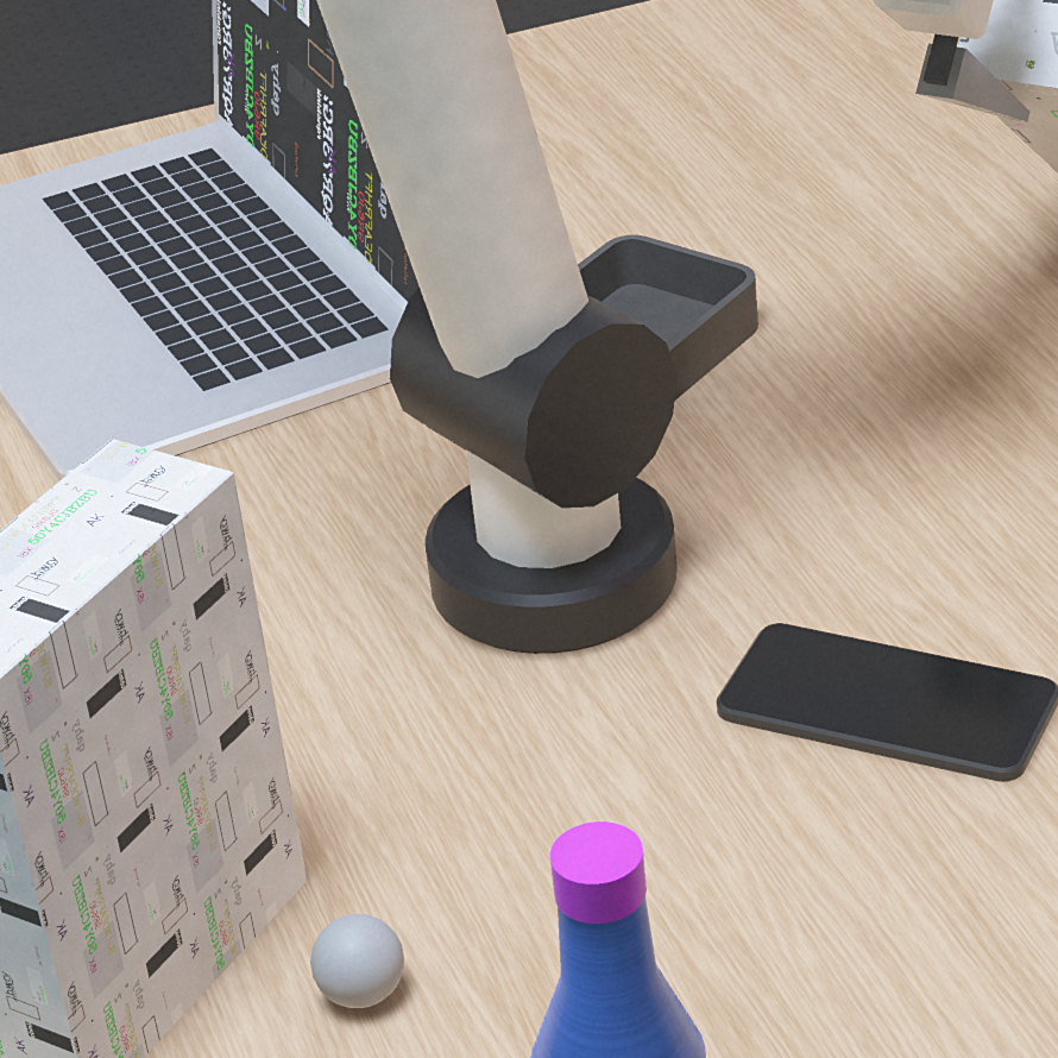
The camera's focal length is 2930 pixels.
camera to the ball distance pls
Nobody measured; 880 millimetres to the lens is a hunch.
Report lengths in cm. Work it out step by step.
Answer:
Actual span ≈ 3.8 cm
Opposite edges: (310, 961), (403, 961)
Span in pixels = 403 - 310 = 93 px
Depth = focal length * actual span / span in pixels = 2930 * 3.8 / 93 = 119.7 cm
